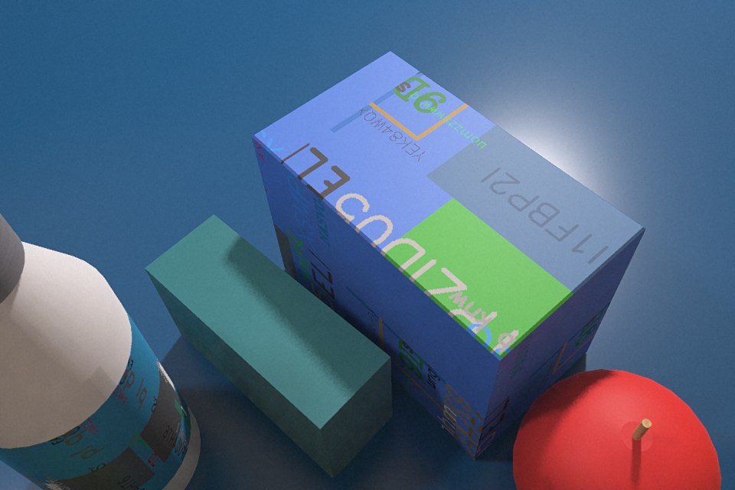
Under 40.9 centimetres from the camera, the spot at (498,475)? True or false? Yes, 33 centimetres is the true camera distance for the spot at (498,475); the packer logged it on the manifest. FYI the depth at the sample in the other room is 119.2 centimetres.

true

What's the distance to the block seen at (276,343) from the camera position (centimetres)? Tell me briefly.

30.1 centimetres from the camera.

